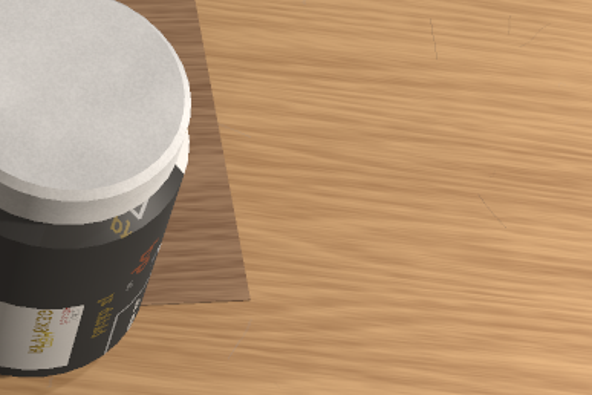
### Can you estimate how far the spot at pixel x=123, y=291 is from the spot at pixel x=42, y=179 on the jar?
61 mm

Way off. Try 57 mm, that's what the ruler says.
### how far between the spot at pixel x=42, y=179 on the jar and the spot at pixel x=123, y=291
57 mm

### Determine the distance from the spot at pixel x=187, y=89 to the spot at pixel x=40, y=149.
40 mm

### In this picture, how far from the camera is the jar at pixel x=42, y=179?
495 mm

